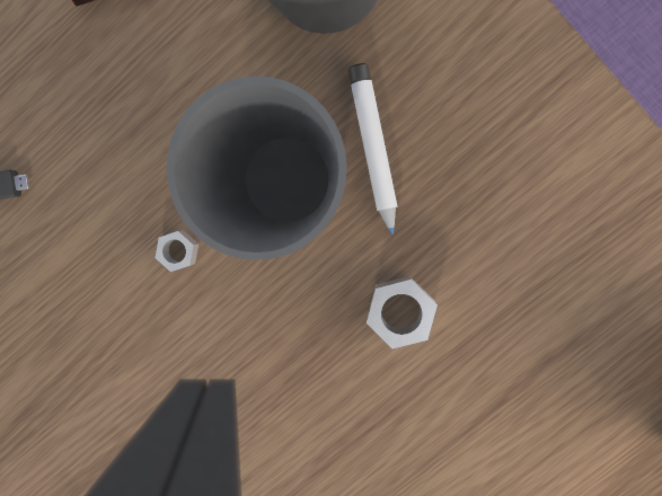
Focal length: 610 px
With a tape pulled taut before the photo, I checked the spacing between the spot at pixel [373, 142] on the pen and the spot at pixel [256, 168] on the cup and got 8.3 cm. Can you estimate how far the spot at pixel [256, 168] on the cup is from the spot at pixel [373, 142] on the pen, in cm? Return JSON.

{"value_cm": 8.3}

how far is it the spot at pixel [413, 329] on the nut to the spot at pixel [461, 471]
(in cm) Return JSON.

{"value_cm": 11.2}

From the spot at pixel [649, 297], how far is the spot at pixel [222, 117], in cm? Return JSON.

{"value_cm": 30.4}

